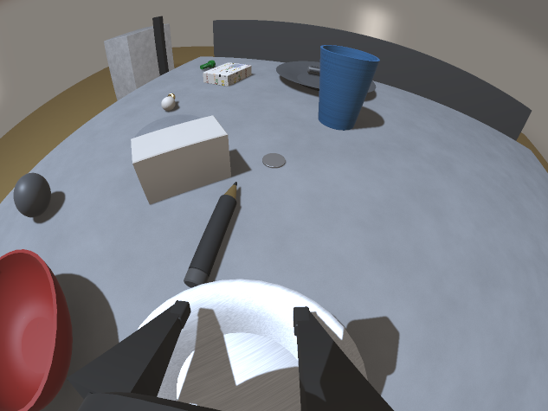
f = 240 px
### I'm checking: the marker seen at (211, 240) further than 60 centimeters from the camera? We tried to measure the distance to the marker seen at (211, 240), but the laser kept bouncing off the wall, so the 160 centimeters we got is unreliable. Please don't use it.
no

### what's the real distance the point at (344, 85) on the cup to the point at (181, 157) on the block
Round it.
21 centimeters

